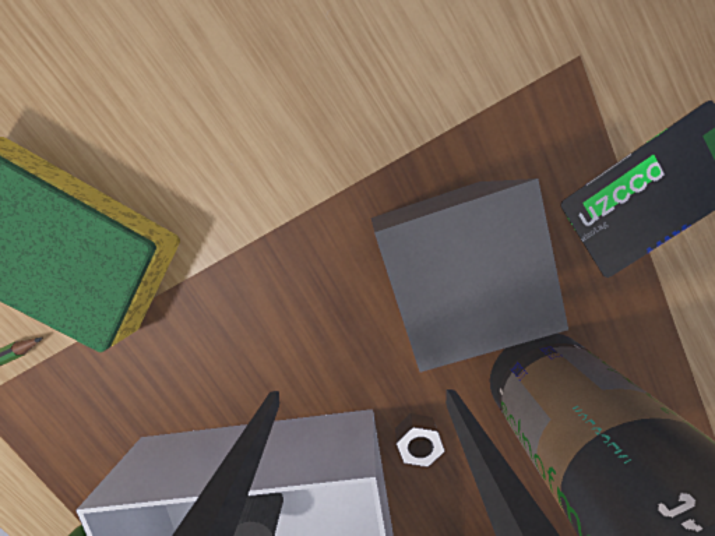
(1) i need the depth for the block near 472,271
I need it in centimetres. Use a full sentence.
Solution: Relative to the camera, the block near 472,271 sits at a depth of 12.6 cm.
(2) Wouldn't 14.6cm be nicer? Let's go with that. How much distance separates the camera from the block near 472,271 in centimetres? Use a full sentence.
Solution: Along the camera's viewing axis, the block near 472,271 is 12.6 cm out.
